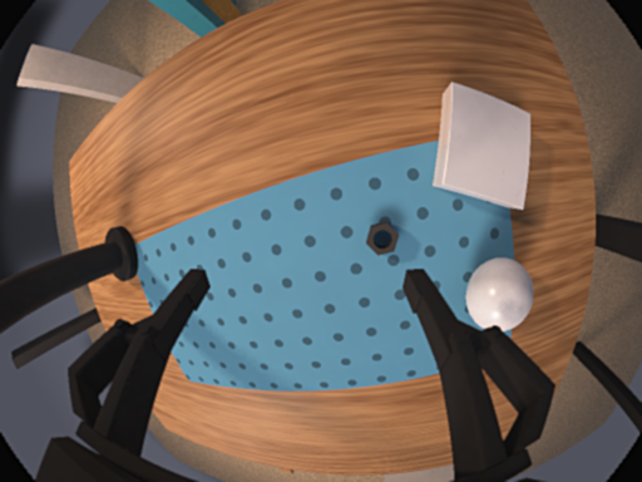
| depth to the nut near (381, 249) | 19.5cm |
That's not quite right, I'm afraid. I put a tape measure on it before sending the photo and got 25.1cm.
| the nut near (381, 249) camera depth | 25.1cm |
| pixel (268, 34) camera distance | 23.7cm |
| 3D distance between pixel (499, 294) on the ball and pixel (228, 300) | 35.3cm |
